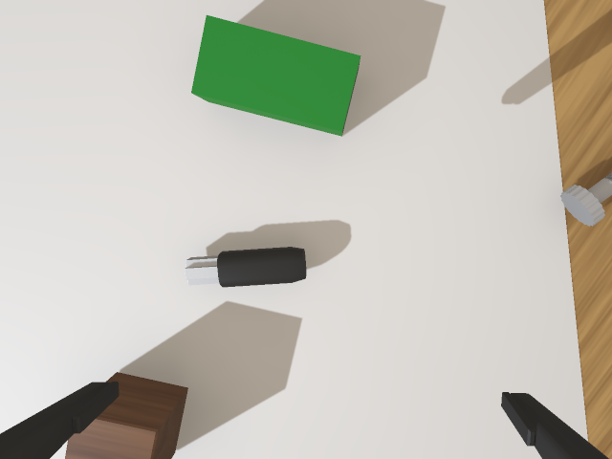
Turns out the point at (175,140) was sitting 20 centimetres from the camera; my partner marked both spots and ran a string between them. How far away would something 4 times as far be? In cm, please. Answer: 80
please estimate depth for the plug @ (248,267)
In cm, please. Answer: 19
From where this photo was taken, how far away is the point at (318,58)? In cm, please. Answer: 16.8
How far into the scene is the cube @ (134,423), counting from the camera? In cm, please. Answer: 18.3
